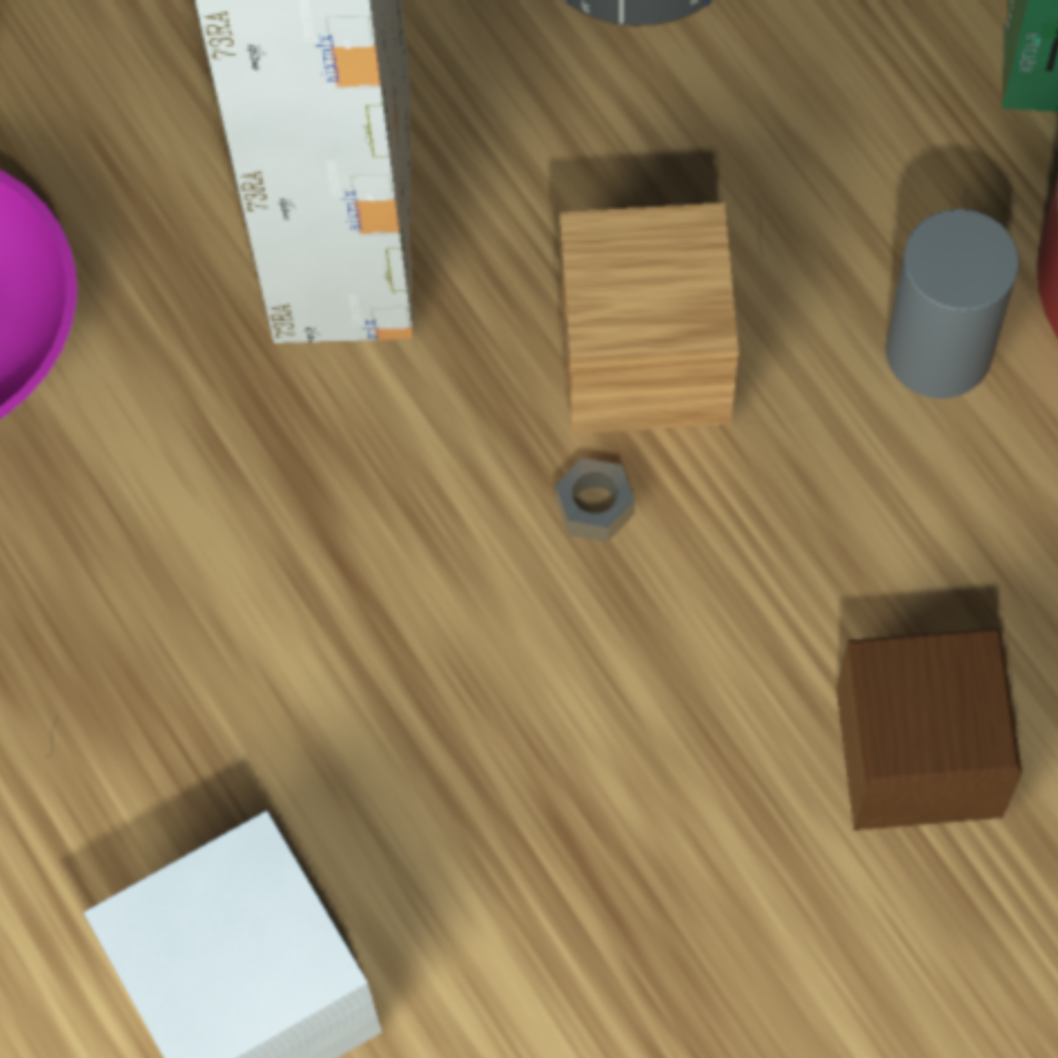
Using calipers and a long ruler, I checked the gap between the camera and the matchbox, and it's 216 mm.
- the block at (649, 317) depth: 755 mm
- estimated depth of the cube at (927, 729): 720 mm
